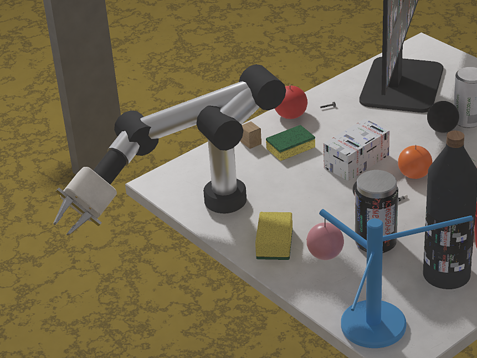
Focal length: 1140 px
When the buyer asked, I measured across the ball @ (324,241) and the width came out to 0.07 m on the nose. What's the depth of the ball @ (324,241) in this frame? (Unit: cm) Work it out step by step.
Real size ≈ 7.0 cm (given)
Opposite edges: (309, 231), (340, 251)
Size in pixels = √((340 − 309)² + (251 − 231)²) = 37 px
Depth = focal length × real size / size in pixels = 1140 × 7.0 / 37 = 215.7 cm
